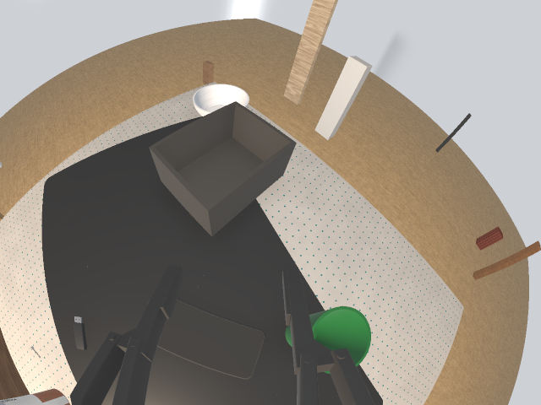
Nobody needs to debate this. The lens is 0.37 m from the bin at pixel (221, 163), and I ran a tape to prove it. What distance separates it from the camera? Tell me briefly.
The depth of the bin at pixel (221, 163) is 0.37 m.

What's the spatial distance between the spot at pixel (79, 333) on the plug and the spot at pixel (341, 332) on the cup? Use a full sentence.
The 3D distance between the spot at pixel (79, 333) on the plug and the spot at pixel (341, 332) on the cup comes to 0.361 m.

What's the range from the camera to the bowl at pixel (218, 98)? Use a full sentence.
Along the camera's viewing axis, the bowl at pixel (218, 98) is 0.447 m out.

